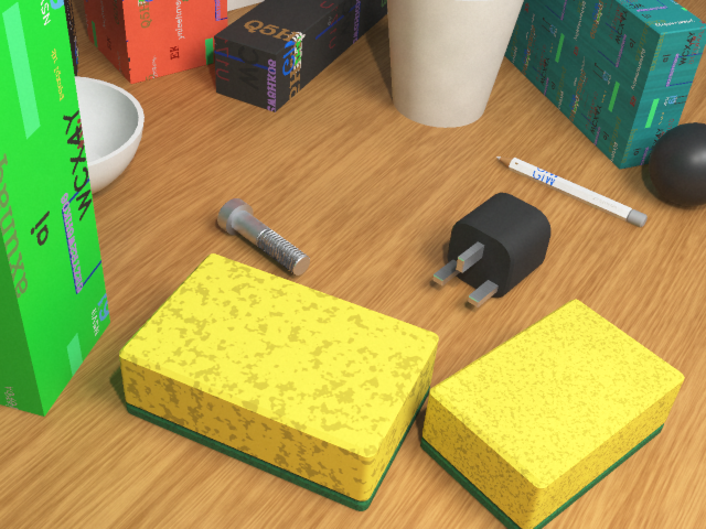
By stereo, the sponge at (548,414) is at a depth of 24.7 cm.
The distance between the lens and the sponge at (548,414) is 24.7 cm.
